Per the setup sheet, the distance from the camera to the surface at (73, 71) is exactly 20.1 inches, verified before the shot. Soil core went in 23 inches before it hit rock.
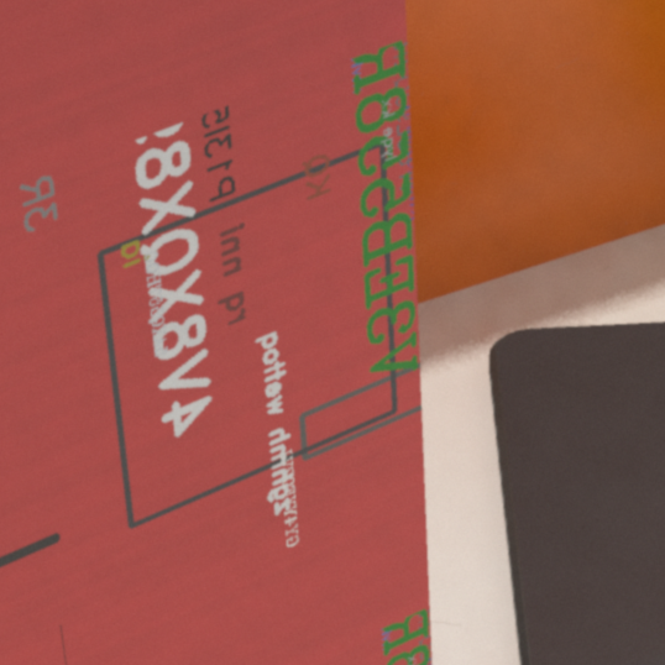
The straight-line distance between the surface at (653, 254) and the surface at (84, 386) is 13.9 inches.
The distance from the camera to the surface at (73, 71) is 20.1 inches.
